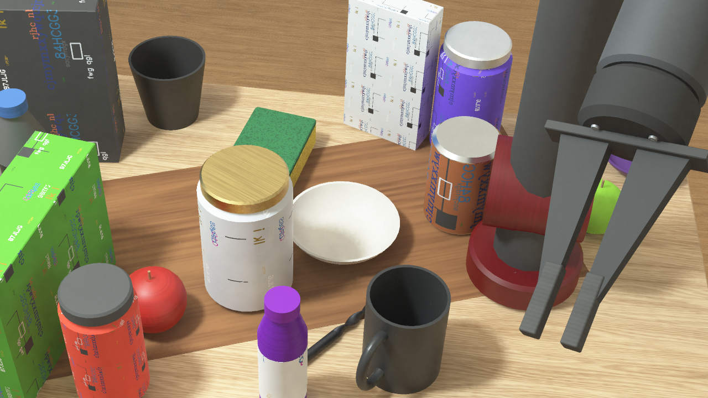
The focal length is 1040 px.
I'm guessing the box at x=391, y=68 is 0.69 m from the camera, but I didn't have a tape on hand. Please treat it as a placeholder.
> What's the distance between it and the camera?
1.153 m.
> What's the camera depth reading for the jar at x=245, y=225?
0.937 m.
